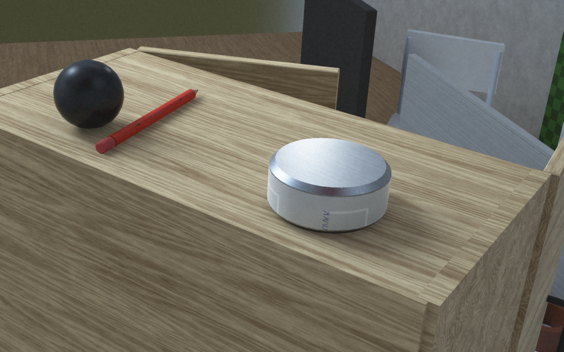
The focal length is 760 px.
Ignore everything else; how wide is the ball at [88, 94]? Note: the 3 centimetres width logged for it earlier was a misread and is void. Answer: Approximately 6 centimetres.
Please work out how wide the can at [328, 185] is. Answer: Approximately 8 centimetres.
